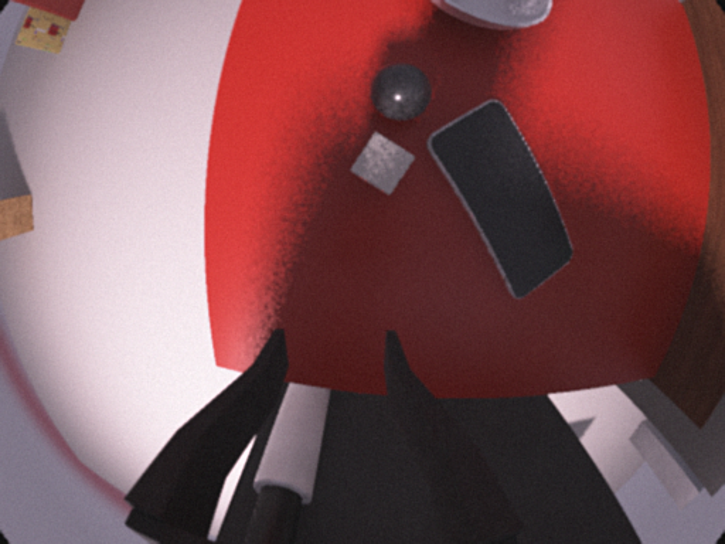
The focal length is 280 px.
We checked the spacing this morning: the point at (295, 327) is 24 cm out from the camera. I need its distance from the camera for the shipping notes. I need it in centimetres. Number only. 24
